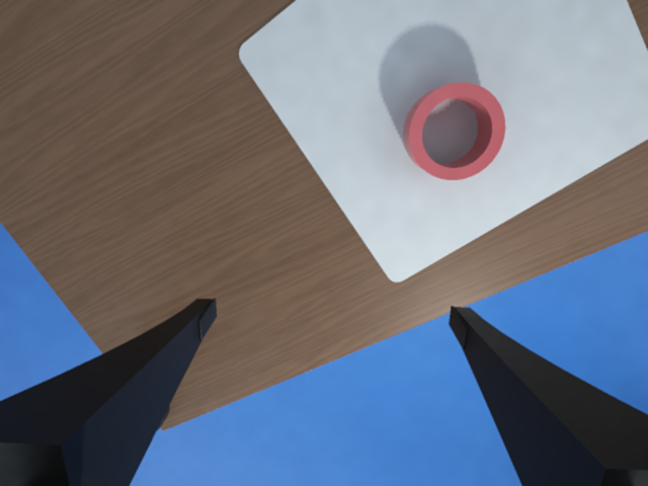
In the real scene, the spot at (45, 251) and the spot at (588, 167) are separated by 29.1 in, point to point.
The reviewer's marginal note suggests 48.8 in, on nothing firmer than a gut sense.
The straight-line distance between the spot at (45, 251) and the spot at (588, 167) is 29.1 in.
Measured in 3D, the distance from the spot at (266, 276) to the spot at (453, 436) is 62.7 in.
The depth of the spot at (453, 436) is 68 in.
